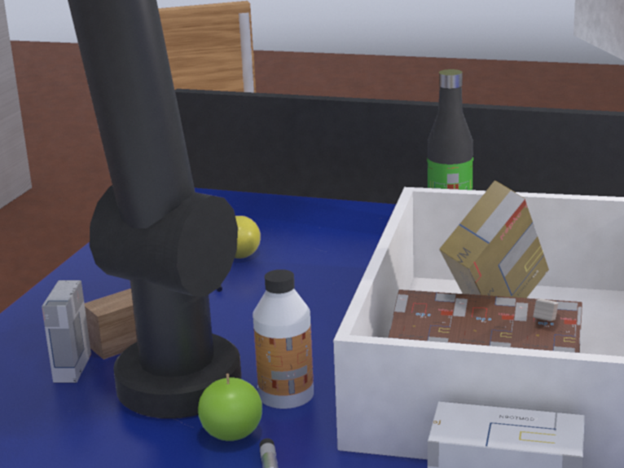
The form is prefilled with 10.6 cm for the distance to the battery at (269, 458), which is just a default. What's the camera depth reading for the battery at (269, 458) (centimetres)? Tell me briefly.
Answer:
The depth is 105.4 cm.
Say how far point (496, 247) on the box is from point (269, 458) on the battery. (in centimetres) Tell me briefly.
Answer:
About 31.9 cm.
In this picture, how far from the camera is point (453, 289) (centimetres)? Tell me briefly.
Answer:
The depth is 139.4 cm.
